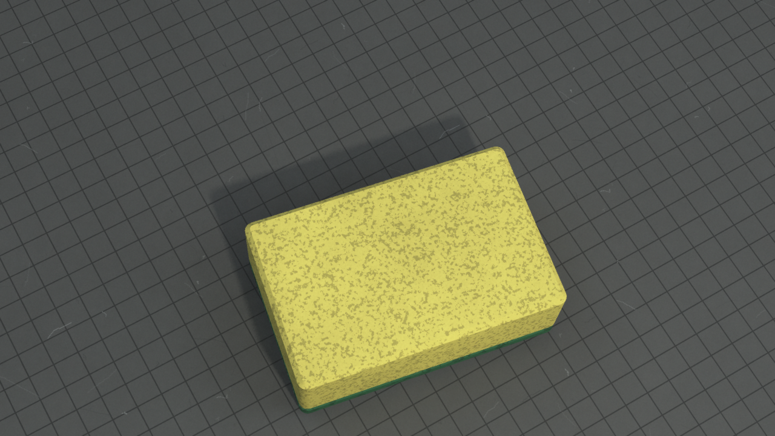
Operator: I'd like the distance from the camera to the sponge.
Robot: Approximately 50.8 cm
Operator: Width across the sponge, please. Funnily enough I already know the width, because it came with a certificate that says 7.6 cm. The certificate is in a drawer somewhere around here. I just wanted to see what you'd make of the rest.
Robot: 7.6 cm
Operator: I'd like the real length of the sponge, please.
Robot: Approximately 10.8 cm
